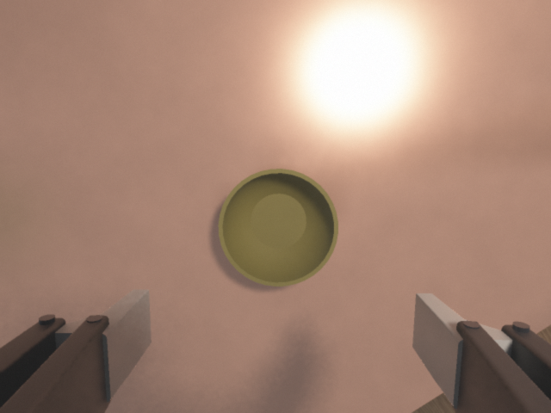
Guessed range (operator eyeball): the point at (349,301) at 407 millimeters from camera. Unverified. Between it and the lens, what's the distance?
306 millimeters.

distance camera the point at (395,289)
304 millimeters.

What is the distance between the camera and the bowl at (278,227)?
294 millimeters.

